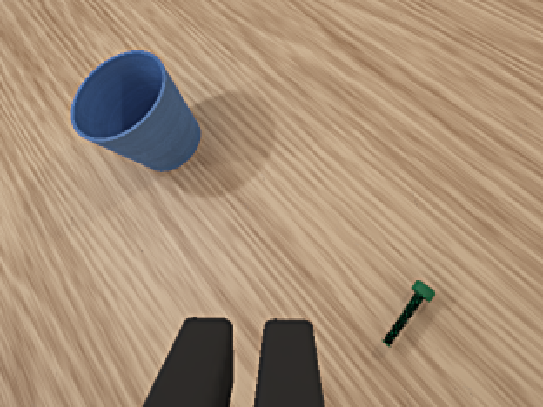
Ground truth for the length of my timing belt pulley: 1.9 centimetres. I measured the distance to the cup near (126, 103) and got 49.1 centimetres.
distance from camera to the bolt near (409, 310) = 35.5 centimetres
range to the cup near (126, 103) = 49.1 centimetres
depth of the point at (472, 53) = 42 centimetres
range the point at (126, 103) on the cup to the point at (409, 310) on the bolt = 31.1 centimetres
